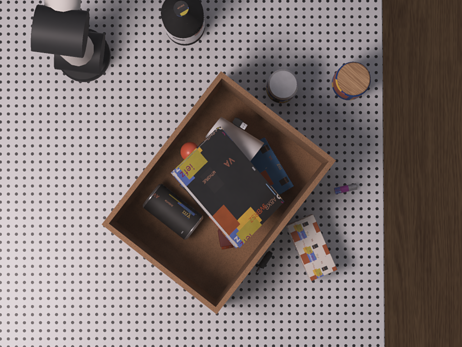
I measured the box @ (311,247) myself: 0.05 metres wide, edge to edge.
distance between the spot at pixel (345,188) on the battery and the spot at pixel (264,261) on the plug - 0.19 metres
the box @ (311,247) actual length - 0.1 metres
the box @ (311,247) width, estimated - 0.05 metres
